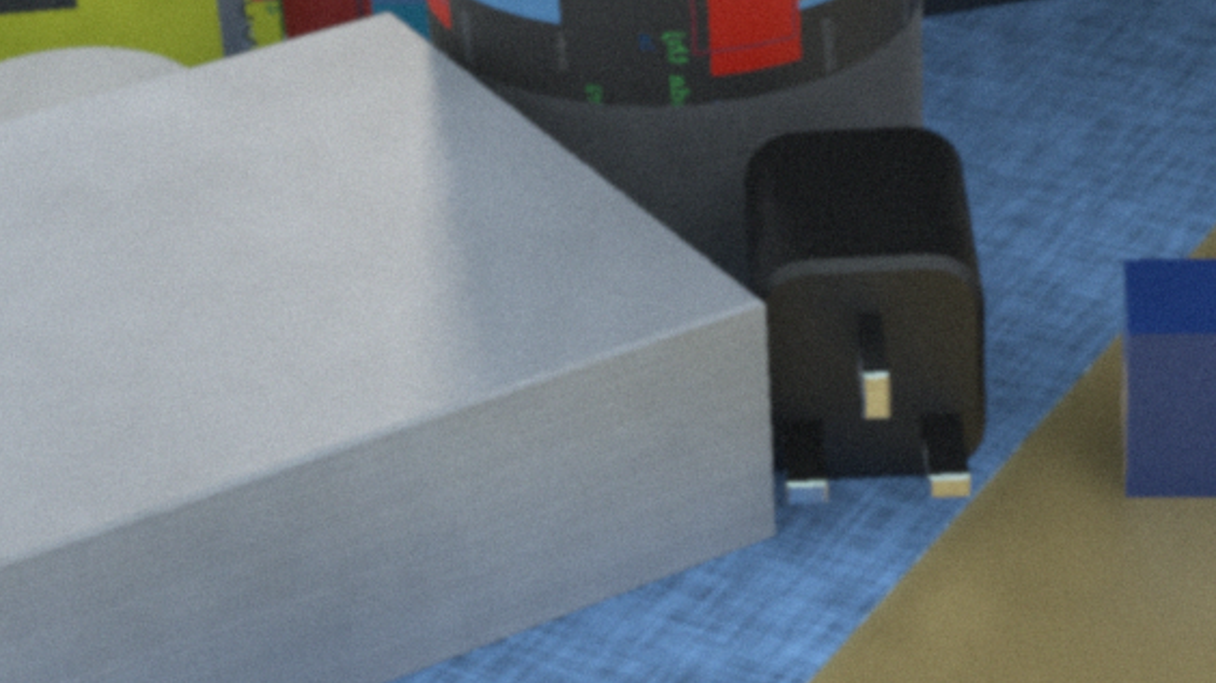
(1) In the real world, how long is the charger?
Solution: about 5.8 cm
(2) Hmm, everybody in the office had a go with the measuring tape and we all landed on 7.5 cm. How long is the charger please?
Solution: 7.5 cm
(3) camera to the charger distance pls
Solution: about 71.2 cm
